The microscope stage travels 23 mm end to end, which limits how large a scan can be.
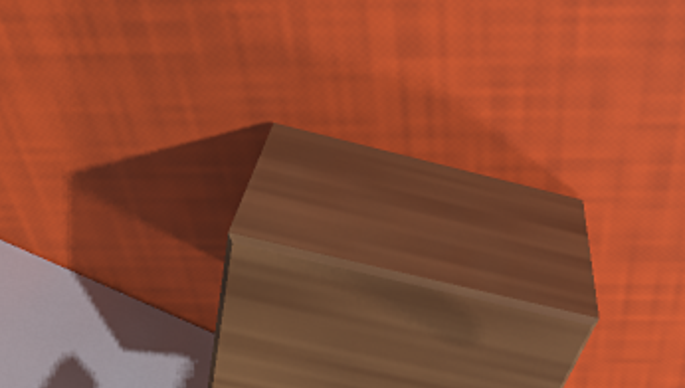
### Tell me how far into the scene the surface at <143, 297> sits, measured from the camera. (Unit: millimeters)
About 209 millimetres.

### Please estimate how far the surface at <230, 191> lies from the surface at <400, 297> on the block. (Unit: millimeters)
About 56 millimetres.

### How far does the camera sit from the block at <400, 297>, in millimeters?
About 146 millimetres.

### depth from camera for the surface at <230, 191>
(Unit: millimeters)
About 186 millimetres.

